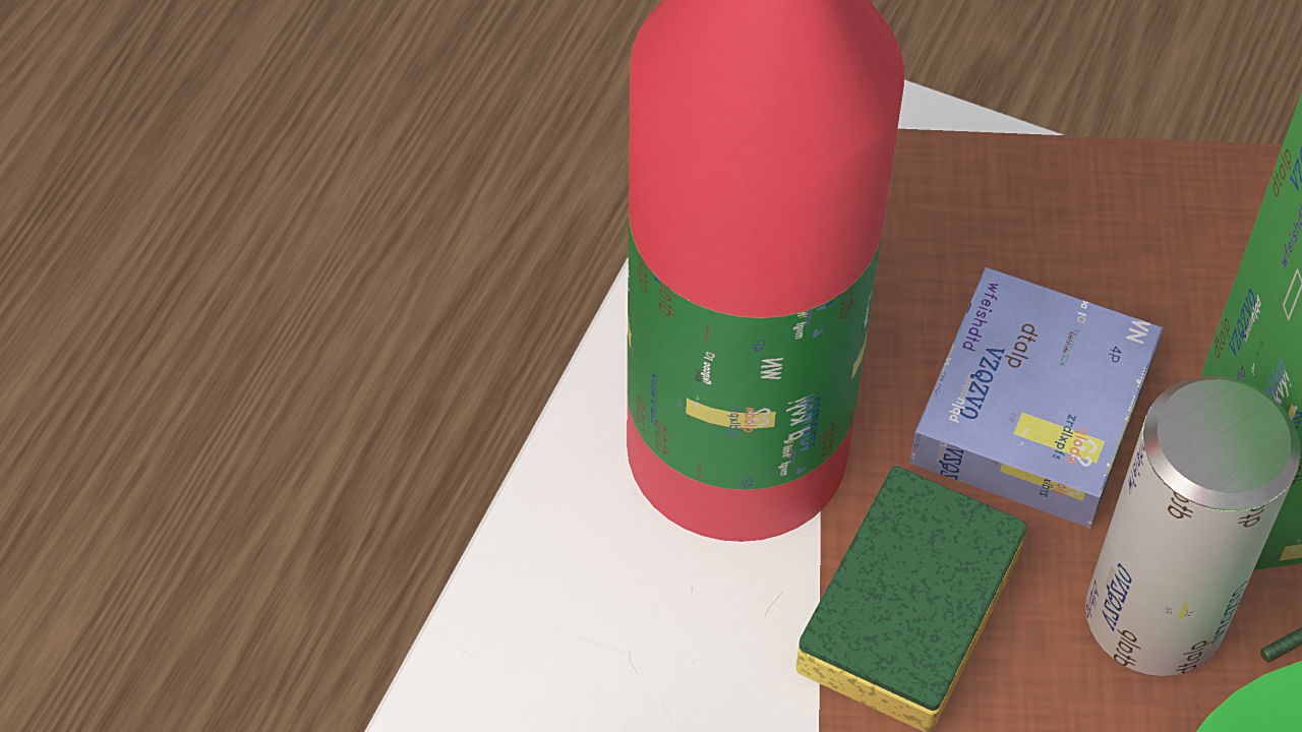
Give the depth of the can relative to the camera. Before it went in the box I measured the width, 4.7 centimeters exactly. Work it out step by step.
Real span = 4.7 cm, as given
Opposite edges: (1120, 496), (1258, 557)
Span in pixels = √((1258 - 1120)² + (557 - 496)²) = 151 px
Focal length ≈ 2560 px
Distance from the camera = focal length × real span / span in pixels = 2560 × 4.7 / 151 = 79.7 cm
